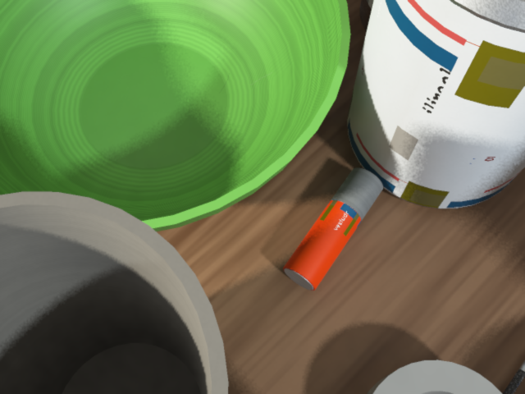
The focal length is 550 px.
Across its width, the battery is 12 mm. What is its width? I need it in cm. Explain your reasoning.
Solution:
Actual size = 1.2 cm (from the question)
So the width is 1.2 cm.
